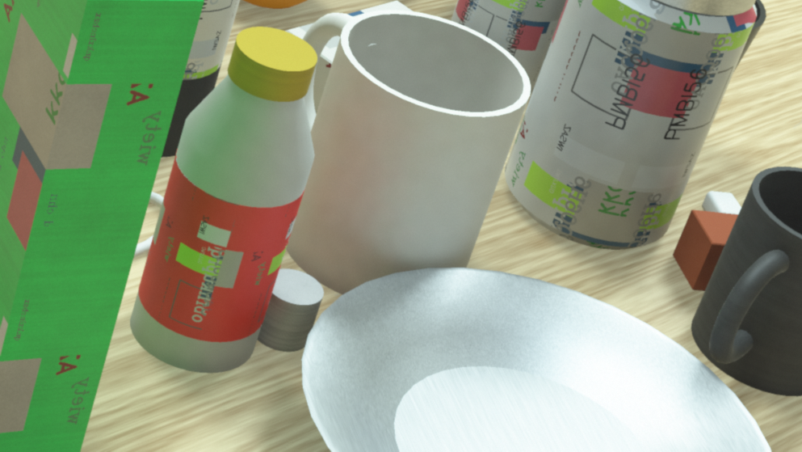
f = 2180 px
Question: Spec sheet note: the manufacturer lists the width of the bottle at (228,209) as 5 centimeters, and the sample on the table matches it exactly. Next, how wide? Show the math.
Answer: Actual span: about 5.0 cm (from the question)
So the width is 5.0 cm.
